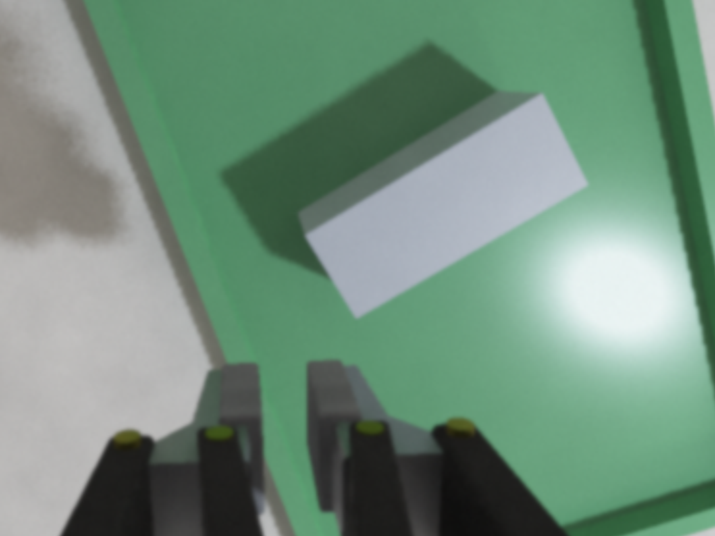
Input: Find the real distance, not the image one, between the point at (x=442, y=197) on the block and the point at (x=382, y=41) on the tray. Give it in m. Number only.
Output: 0.054
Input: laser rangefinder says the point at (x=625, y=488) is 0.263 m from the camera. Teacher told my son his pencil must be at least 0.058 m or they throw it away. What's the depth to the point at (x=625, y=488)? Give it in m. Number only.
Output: 0.263
